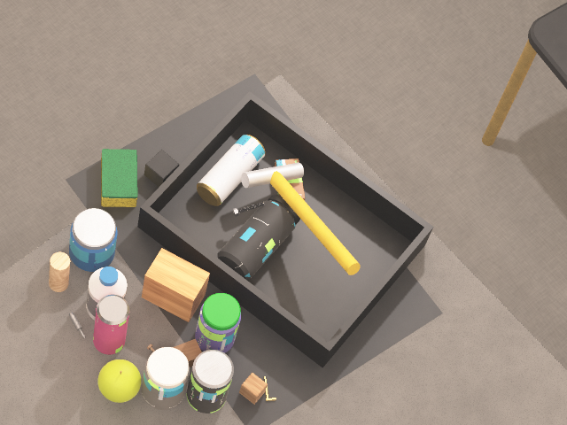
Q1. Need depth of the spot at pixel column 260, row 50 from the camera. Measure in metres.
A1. 4.29 m

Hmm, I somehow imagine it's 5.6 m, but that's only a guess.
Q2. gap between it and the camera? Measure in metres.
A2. 4.29 m

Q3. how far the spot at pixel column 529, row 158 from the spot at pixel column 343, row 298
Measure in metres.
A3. 1.16 m

